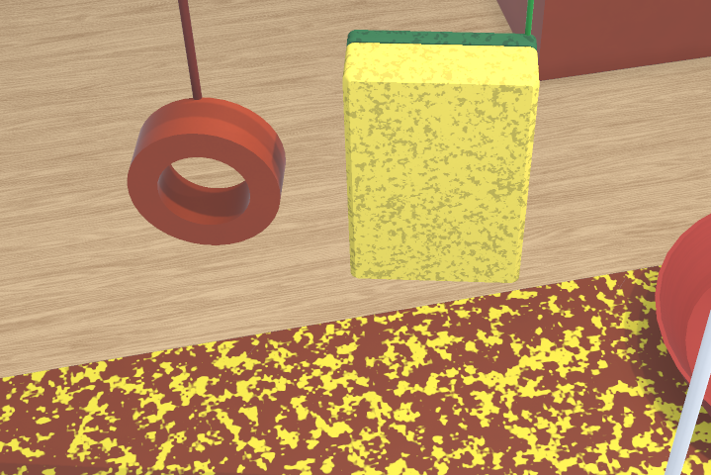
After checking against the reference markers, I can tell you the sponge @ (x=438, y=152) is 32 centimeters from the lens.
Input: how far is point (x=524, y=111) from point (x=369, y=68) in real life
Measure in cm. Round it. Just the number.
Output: 4
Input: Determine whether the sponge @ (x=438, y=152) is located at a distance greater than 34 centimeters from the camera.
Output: no
